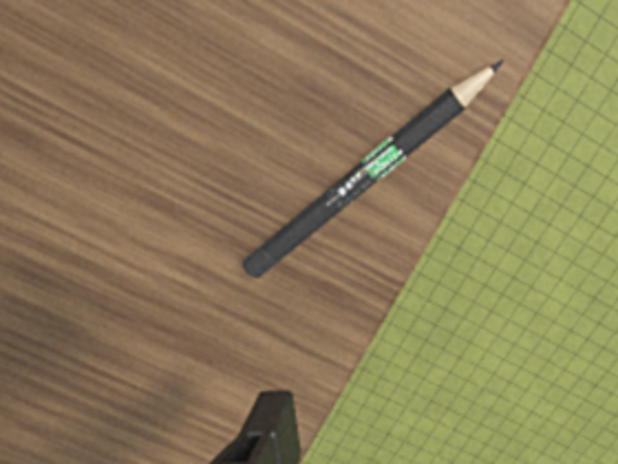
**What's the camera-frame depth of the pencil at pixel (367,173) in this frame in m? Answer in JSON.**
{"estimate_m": 0.209}

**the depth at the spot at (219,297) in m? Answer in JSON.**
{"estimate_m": 0.243}

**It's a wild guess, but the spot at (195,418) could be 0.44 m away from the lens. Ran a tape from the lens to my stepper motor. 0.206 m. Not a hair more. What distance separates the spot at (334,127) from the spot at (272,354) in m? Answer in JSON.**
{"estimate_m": 0.093}

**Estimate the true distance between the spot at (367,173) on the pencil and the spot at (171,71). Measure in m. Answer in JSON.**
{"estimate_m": 0.071}

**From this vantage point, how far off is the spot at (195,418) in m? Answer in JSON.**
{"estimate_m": 0.263}

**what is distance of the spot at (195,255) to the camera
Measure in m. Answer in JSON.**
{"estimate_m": 0.239}

